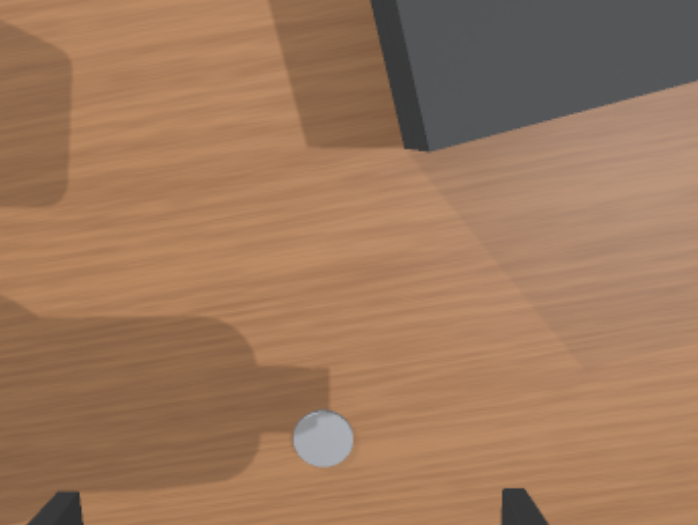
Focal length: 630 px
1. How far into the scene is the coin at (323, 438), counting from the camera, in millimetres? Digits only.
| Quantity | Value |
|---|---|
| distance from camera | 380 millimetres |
380
